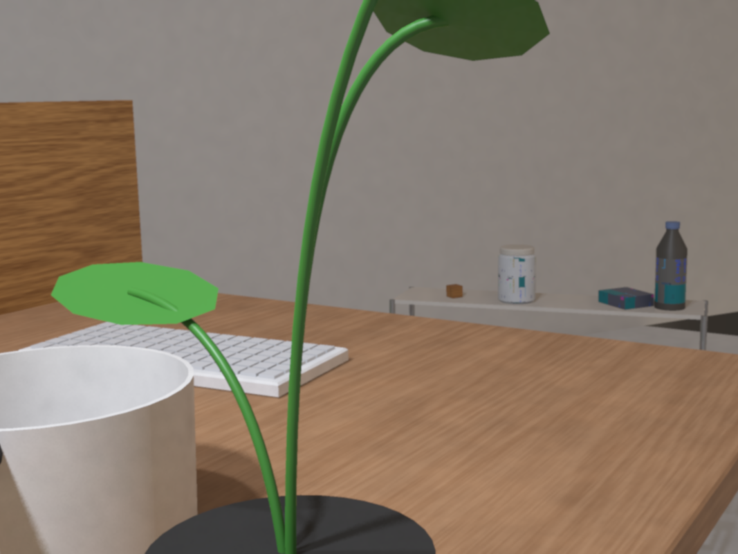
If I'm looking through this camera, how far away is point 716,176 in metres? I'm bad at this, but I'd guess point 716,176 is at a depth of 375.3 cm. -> 4.944
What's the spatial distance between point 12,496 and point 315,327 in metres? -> 0.623
